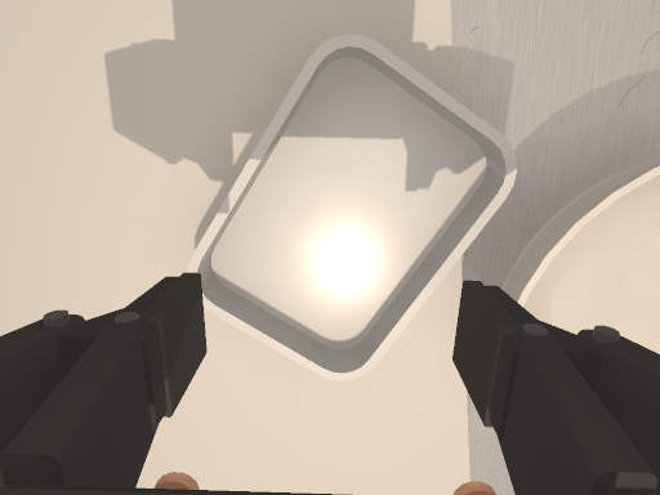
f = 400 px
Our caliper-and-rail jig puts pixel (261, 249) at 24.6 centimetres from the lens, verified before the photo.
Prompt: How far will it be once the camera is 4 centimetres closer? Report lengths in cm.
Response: 20.6 centimetres

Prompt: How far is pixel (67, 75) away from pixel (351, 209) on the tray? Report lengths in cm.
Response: About 17.4 centimetres

